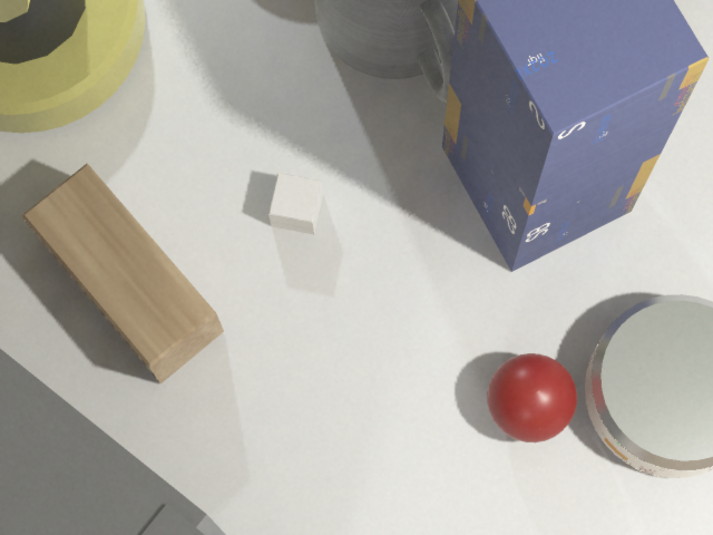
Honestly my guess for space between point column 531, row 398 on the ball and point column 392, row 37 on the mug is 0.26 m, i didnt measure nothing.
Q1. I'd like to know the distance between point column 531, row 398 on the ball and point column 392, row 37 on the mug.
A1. Looks like 0.188 m.

